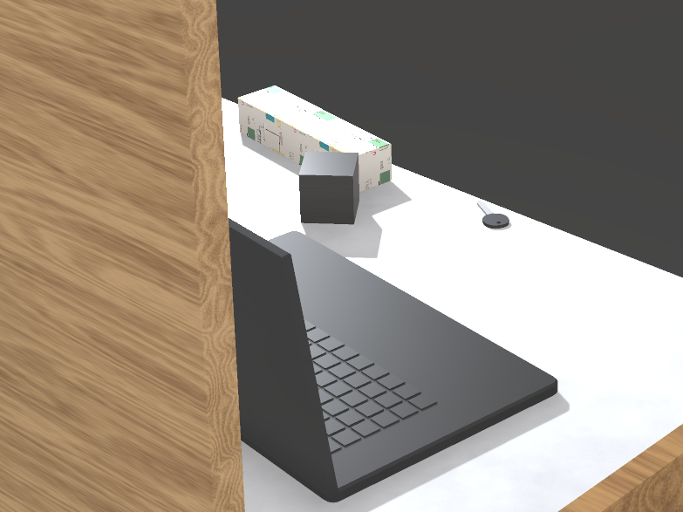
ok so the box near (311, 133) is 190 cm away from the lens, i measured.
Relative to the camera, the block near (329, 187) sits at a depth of 179.9 cm.
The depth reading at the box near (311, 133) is 190 cm.
